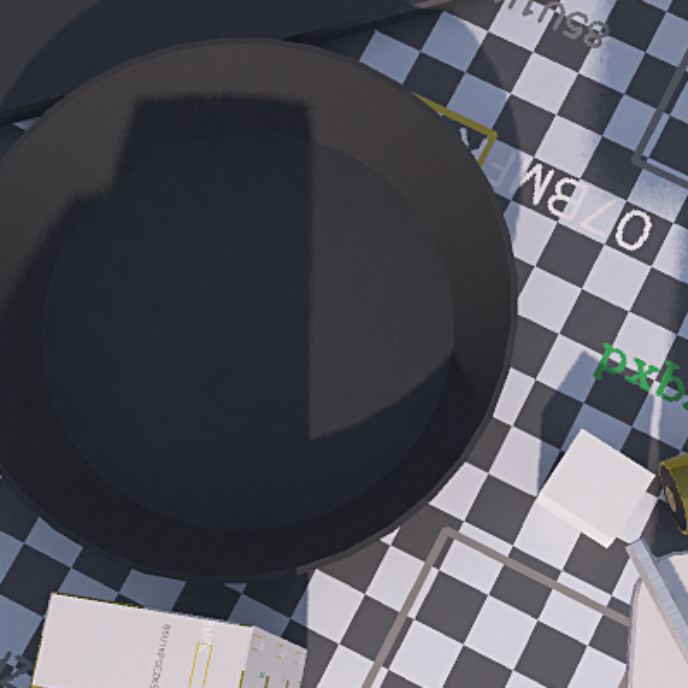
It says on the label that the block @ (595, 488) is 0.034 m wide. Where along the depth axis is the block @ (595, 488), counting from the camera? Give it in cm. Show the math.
Physical size: about 3.4 cm (your figure)
Opposite edges: (559, 465), (630, 511)
Size in the image = sqrt((630 - 559)^2 + (511 - 465)^2) = 85 px
Focal length: about 1380 px
Depth = focal length * physical size / size in the image = 1380 * 3.4 / 85 = 55.2 cm
